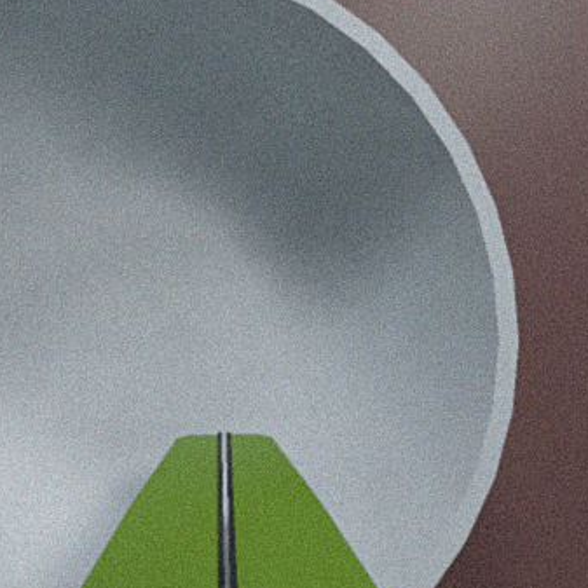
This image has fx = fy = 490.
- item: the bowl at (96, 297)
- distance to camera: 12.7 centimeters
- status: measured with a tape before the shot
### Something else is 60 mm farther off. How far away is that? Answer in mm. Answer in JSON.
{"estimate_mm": 187}

